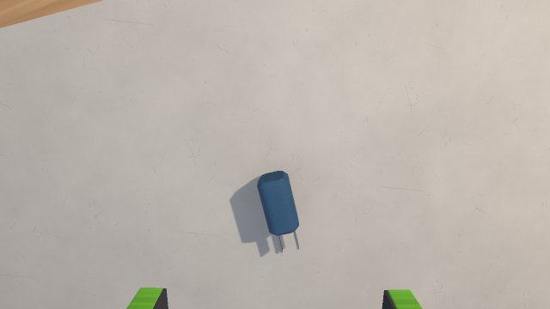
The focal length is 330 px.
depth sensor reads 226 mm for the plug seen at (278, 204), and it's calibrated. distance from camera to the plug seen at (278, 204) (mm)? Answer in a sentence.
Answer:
The plug seen at (278, 204) is at a depth of 226 mm.
